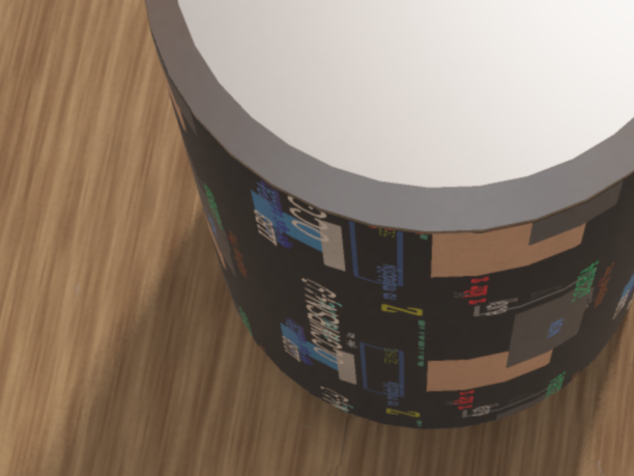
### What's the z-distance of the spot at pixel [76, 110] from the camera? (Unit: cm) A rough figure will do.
35 cm

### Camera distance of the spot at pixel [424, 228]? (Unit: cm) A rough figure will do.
22 cm

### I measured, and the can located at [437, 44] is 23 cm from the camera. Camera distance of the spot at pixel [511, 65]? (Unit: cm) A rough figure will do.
23 cm

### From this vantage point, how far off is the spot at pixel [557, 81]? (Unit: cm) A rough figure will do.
23 cm

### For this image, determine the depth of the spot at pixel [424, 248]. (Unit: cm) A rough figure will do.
23 cm

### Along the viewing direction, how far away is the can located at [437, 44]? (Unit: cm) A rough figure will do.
23 cm

